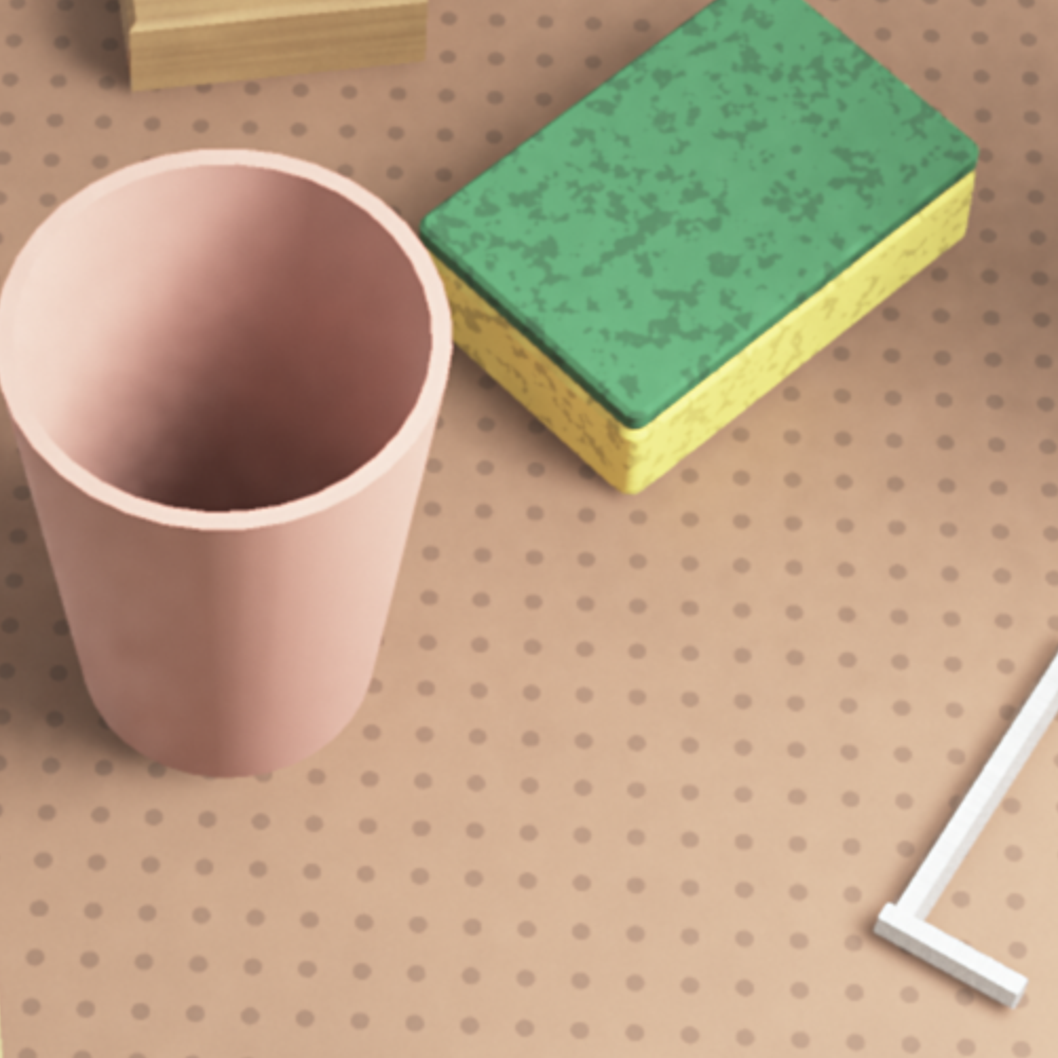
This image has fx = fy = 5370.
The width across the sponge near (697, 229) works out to 2.5 in.
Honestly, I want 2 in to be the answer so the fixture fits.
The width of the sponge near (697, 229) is 2.5 in.
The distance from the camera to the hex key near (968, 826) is 36.1 in.
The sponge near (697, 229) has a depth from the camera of 38 in.
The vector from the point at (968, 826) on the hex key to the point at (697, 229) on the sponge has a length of 4.7 in.
